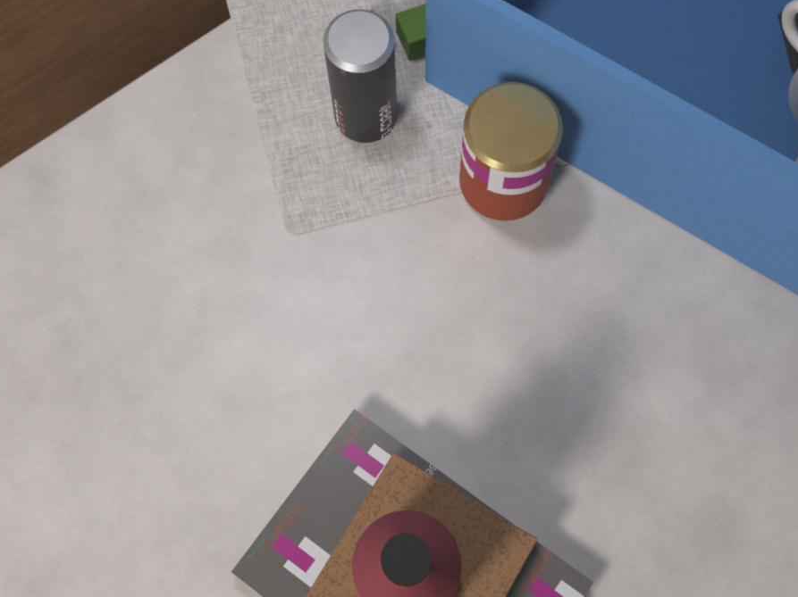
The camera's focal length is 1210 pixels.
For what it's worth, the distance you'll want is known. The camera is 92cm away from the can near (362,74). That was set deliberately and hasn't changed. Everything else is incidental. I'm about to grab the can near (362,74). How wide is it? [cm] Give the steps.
Distance: about 92.0 cm (your figure)
Edges: (328, 77), (395, 74)
Size in pixels = sqrt((395 - 328)^2 + (77 - 74)^2) = 67 px
Actual size = distance * size in pixels / focal length = 92.0 * 67 / 1210 = 5.1 cm
